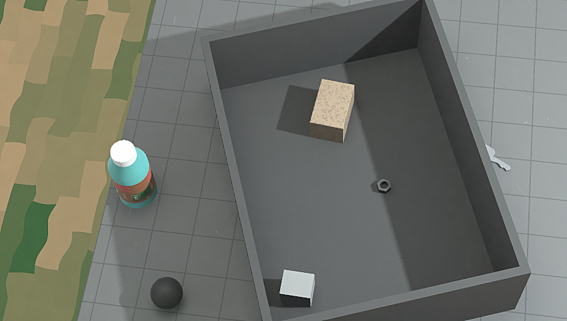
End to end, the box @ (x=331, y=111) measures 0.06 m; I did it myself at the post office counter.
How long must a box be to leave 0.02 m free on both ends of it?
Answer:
0.1 m
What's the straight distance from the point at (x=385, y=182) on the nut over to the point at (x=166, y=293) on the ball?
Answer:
about 0.25 m
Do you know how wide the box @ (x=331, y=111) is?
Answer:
about 0.04 m
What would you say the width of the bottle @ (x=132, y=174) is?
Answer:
about 0.04 m
